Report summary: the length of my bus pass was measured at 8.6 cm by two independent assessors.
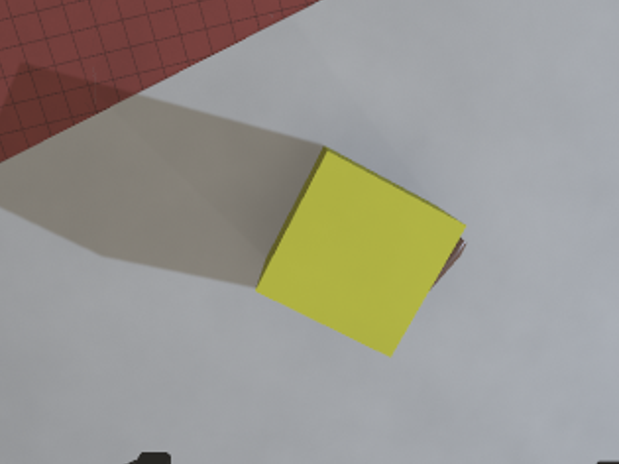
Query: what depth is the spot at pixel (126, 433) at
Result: 32.9 cm.
